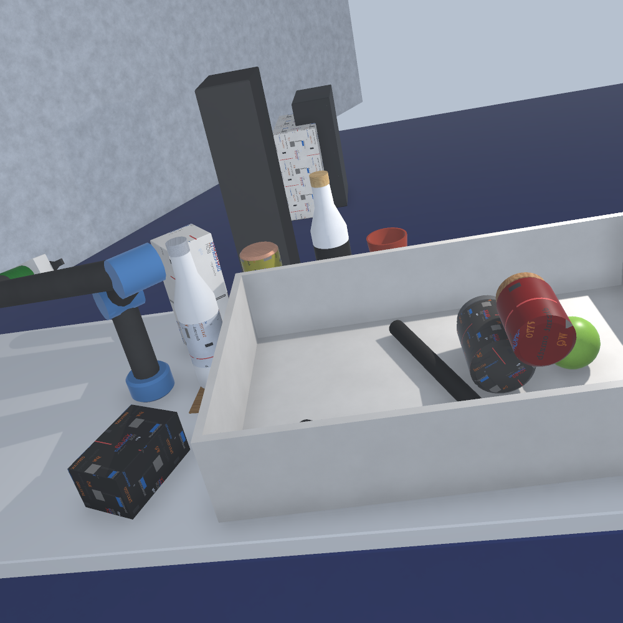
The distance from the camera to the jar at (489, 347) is 83.3 cm.
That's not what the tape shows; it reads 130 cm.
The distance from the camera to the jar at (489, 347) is 130 cm.
